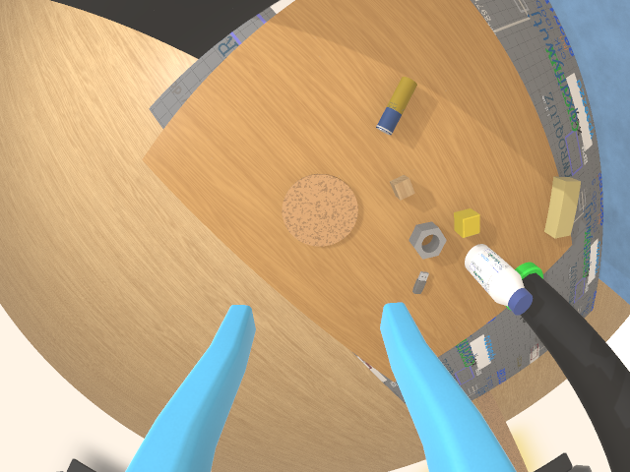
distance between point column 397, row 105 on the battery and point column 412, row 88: 0.03 meters
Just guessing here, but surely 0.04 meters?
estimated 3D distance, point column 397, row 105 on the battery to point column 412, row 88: 0.03 meters
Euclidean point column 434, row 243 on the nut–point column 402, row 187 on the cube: 0.09 meters
